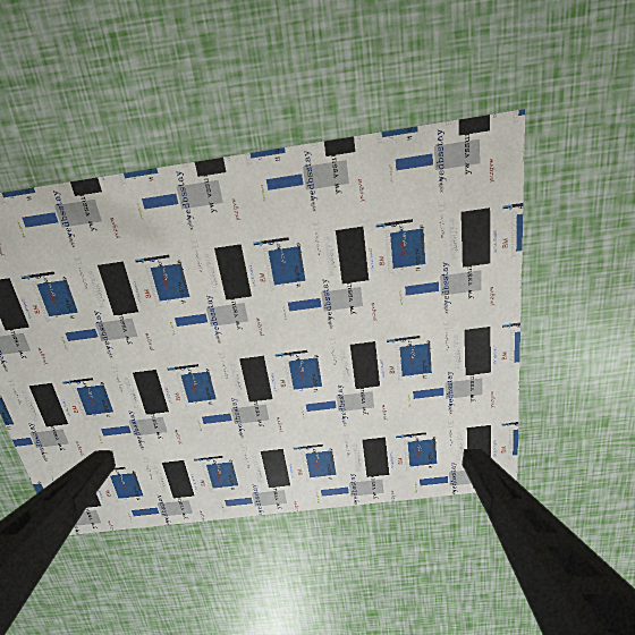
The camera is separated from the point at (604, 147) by 7 inches.
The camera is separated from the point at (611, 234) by 7 inches.
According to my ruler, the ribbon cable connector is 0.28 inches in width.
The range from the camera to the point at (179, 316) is 8 inches.
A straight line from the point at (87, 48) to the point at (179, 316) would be 5 inches long.
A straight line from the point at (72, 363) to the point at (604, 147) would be 11 inches long.
